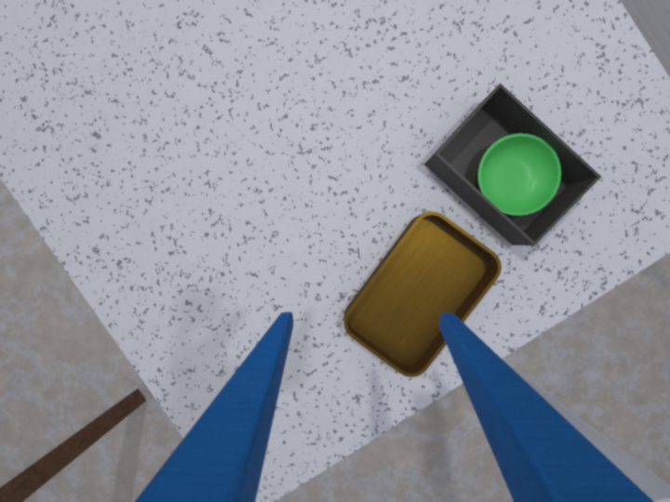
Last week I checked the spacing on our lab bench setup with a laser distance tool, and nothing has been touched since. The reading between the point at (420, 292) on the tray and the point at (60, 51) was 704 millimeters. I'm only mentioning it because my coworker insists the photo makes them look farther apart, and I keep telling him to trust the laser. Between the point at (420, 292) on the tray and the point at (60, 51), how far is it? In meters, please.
0.704 metres.
